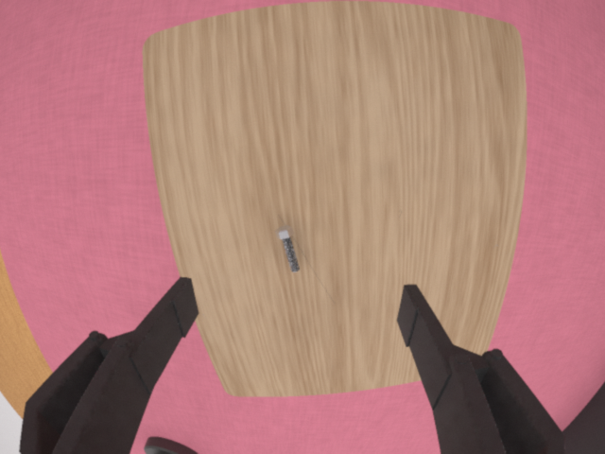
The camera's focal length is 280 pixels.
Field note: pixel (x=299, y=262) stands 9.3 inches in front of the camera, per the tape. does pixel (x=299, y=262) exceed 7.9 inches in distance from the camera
Yes.
